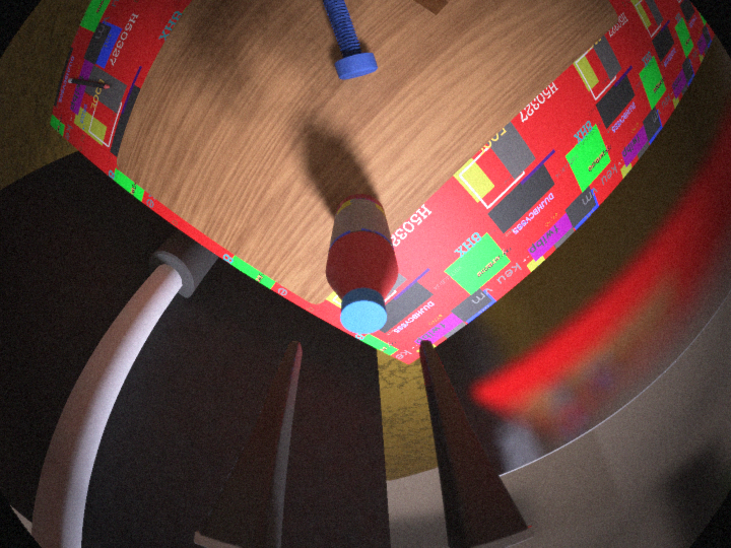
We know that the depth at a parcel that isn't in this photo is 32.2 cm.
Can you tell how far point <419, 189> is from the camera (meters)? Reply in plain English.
Point <419, 189> is at a depth of 0.286 meters.

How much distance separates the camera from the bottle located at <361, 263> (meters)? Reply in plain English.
Measured from the camera, the bottle located at <361, 263> is 0.184 meters away.

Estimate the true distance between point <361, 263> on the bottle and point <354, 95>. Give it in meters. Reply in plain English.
Point <361, 263> on the bottle and point <354, 95> are 0.178 meters apart.

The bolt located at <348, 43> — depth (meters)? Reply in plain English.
The depth at the bolt located at <348, 43> is 0.173 meters.

